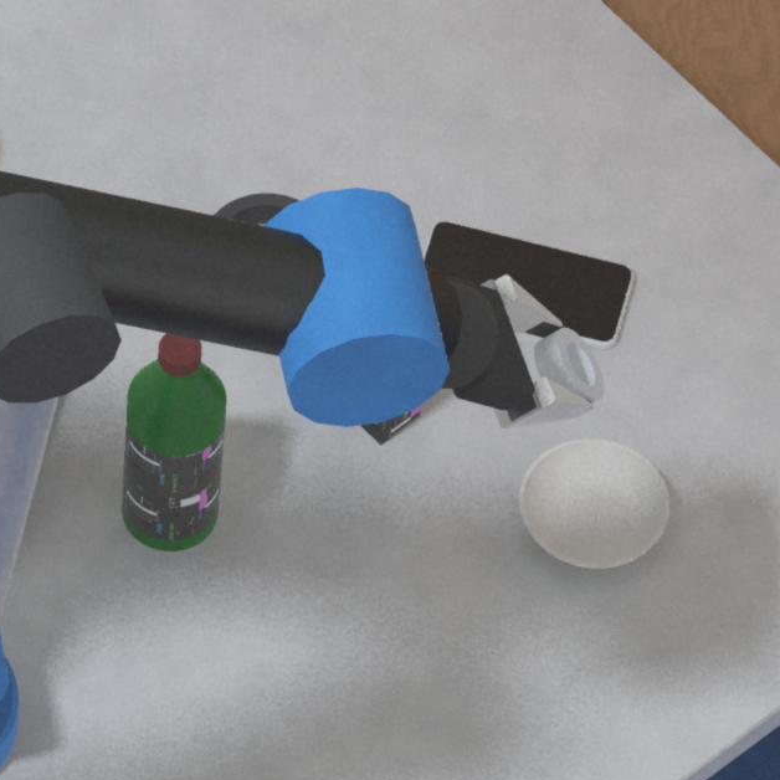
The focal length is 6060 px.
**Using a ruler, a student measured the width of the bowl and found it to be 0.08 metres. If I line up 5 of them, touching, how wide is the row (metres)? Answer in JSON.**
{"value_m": 0.4}

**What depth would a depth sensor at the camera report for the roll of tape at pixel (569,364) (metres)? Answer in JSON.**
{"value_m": 2.99}

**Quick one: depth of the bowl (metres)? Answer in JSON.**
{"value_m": 3.27}

